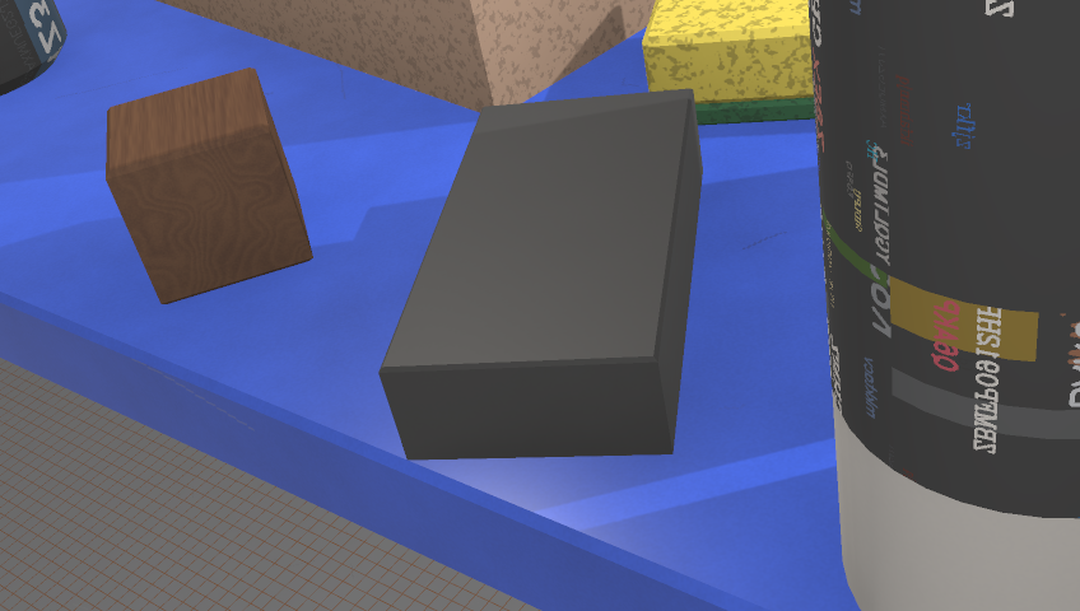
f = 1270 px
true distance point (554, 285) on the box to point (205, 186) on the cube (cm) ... 10
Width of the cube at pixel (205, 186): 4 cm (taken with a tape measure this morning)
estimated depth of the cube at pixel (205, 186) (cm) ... 30
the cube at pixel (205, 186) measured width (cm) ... 4
